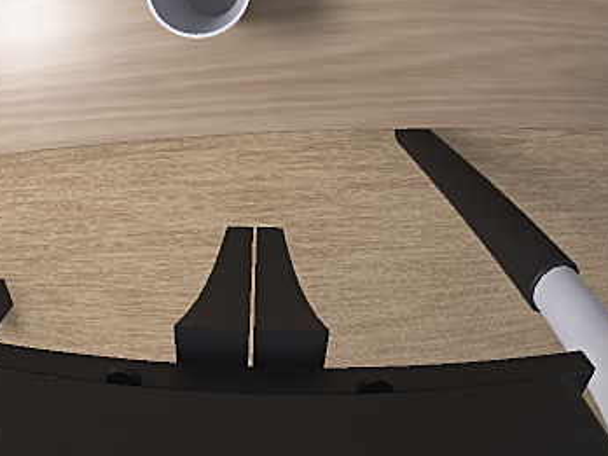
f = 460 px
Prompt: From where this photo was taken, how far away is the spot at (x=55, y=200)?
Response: Roughly 129.8 cm.

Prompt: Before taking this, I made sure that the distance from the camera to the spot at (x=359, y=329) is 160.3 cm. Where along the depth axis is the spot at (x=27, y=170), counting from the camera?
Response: Roughly 124.4 cm.

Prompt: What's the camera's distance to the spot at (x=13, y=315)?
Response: Roughly 149.8 cm.

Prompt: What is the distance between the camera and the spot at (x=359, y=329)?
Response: 160.3 cm.

